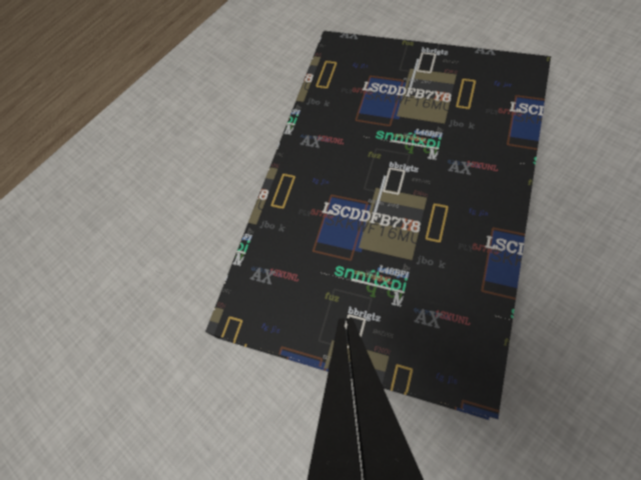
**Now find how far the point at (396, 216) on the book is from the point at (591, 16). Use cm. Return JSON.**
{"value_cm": 21.3}

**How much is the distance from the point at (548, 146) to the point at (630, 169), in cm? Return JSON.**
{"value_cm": 4.6}

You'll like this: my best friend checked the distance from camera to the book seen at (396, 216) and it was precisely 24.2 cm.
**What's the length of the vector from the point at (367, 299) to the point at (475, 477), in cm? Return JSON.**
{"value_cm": 9.6}

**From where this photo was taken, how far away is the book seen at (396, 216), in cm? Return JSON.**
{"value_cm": 24.2}

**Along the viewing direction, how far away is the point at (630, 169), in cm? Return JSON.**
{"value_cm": 25.6}

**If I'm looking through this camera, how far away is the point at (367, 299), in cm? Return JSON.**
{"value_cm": 22.6}

